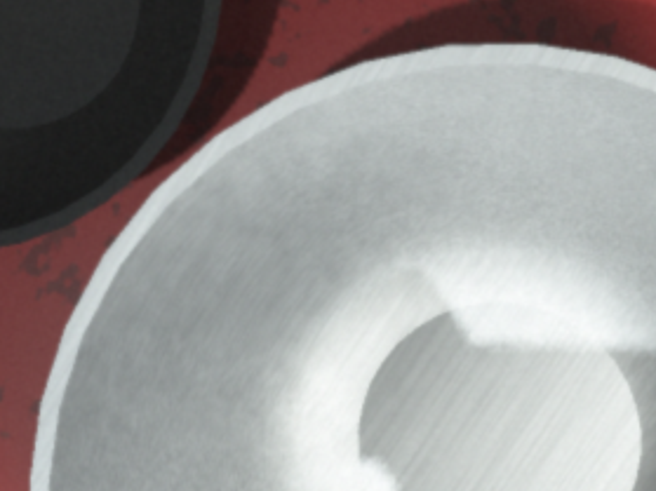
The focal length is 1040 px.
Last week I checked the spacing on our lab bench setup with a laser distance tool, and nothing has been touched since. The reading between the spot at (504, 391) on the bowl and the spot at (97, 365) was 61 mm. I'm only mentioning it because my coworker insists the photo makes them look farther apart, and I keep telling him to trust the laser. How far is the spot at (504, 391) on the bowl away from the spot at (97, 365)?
It comes to 61 mm.
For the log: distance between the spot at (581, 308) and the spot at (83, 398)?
It comes to 72 mm.
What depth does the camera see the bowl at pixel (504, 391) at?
That's 157 mm.
